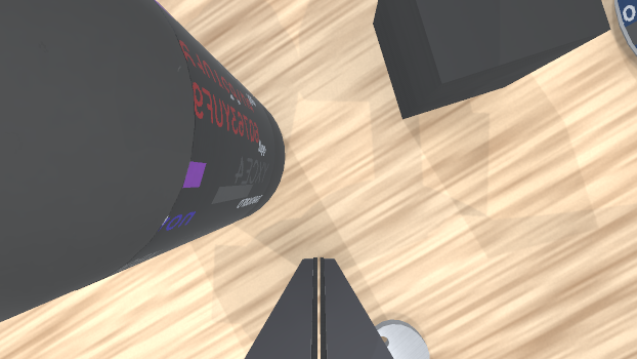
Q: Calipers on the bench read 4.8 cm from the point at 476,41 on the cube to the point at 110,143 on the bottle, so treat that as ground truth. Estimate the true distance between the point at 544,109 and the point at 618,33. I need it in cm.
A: 2.4
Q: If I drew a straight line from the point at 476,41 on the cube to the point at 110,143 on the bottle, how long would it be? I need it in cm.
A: 4.8
